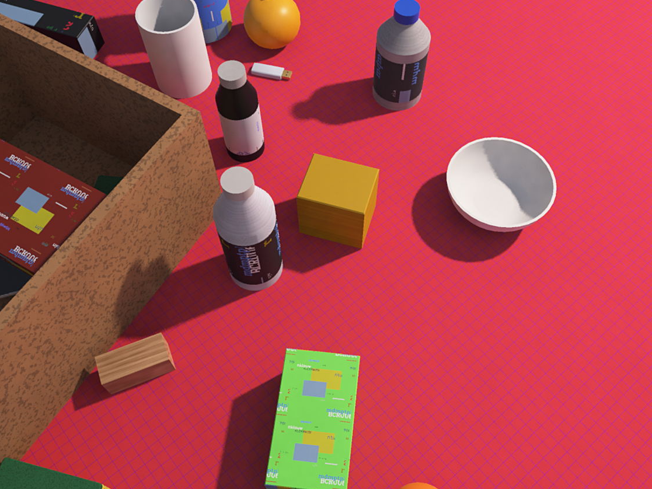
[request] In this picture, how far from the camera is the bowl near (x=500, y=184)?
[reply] About 31.3 inches
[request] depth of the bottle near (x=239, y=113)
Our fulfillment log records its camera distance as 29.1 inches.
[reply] 29.1 inches
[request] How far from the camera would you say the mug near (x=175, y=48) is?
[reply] About 31.3 inches
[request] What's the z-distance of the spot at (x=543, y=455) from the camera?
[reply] About 25.2 inches
